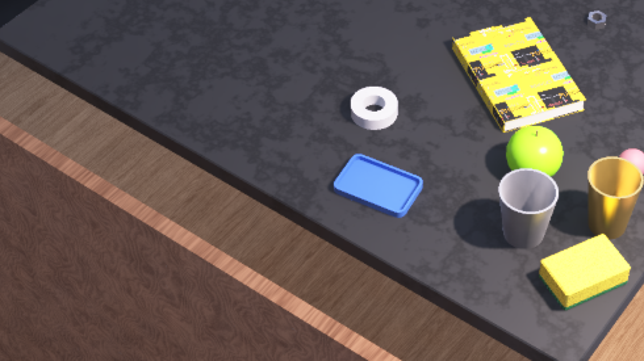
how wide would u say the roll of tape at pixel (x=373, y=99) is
Somewhere near 0.06 metres.
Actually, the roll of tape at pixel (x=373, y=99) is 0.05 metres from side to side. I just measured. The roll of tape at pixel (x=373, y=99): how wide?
According to the information above, 0.05 metres.
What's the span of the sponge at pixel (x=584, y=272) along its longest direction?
0.08 metres end to end.
